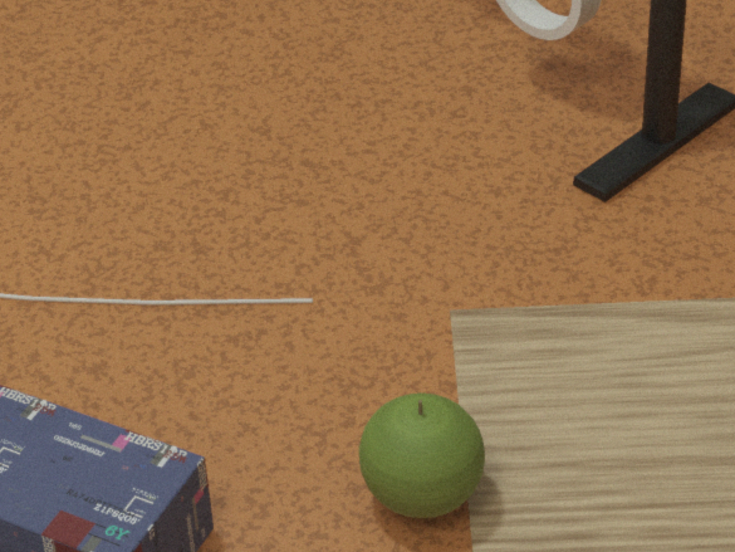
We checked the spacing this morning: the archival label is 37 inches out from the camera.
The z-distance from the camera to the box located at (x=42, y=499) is 44 inches.
